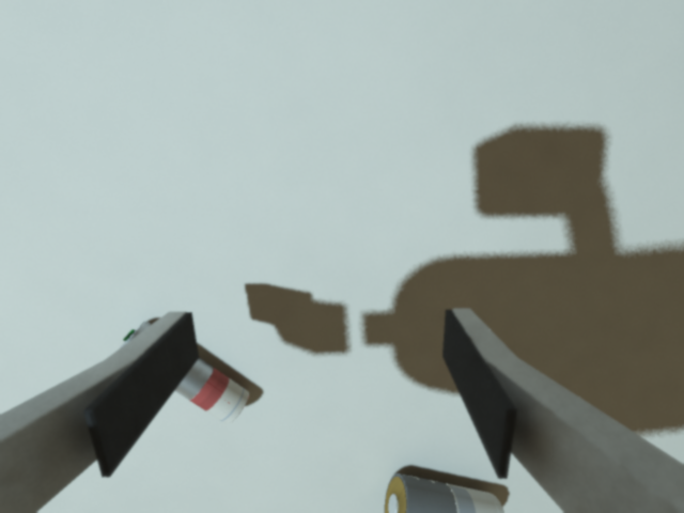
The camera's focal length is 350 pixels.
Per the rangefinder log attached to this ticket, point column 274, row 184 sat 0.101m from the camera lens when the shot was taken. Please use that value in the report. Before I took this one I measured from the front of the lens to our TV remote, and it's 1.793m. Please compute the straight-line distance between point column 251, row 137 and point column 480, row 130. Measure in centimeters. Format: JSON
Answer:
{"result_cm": 6.4}
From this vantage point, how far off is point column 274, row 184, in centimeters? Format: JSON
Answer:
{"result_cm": 10.1}
